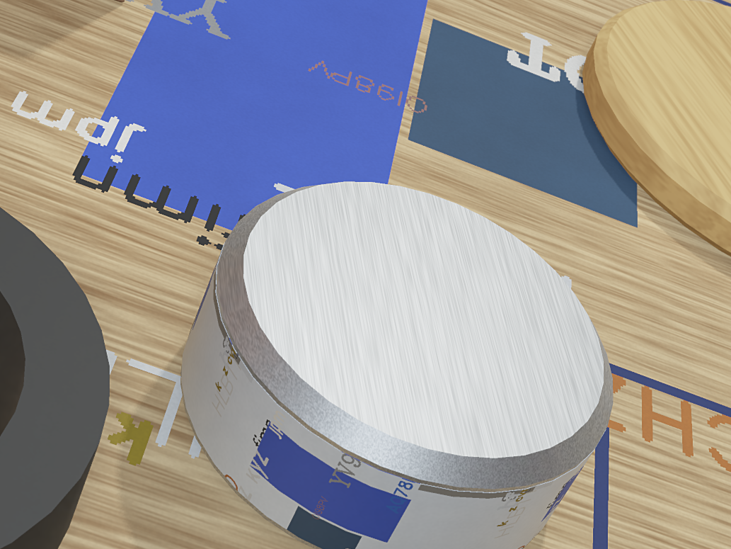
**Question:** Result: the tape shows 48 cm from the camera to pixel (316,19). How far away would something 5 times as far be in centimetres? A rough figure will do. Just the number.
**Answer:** 240

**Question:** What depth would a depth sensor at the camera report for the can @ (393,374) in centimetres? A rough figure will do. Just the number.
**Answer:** 31

